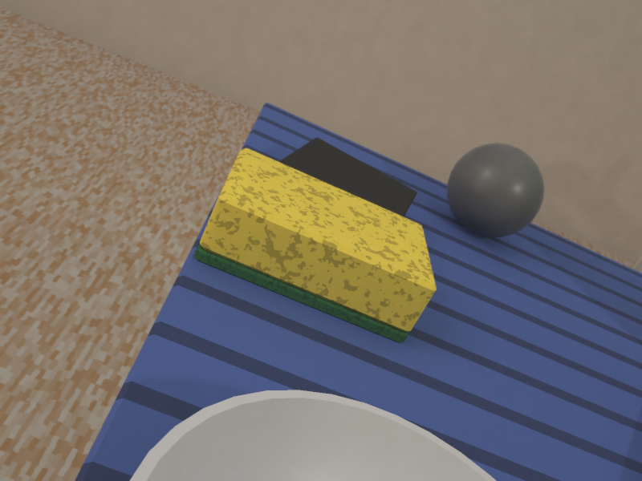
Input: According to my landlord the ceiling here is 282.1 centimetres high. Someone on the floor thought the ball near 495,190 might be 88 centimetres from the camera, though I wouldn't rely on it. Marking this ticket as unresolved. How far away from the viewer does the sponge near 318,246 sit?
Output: Approx. 28.7 centimetres.
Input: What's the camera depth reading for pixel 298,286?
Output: Approx. 29.6 centimetres.
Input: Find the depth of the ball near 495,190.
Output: Approx. 44.3 centimetres.
